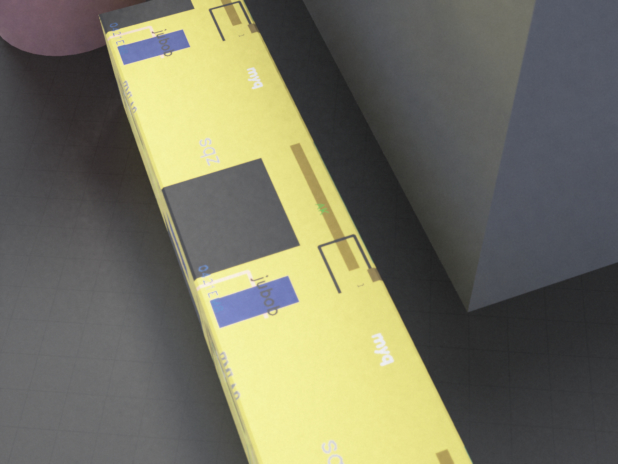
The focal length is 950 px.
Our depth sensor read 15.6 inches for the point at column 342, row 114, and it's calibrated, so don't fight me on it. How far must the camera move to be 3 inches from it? 12.6 inches
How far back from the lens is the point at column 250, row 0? 17.2 inches
